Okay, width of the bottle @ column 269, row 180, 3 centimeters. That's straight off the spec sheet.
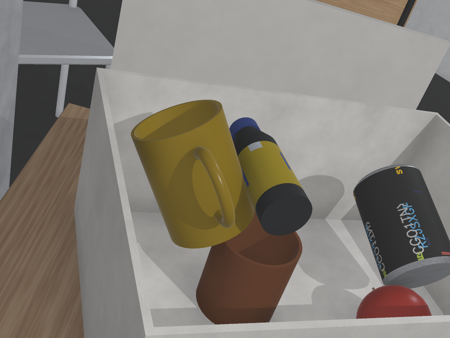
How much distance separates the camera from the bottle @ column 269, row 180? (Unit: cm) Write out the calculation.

Real size ≈ 3.0 cm (your figure)
Edges: (245, 187), (288, 163)
Size in the image = √((288 − 245)² + (187 − 163)²) = 49 px
Focal length ≈ 550 px
Distance = focal length × real size / size in the image = 550 × 3.0 / 49 = 33.7 cm
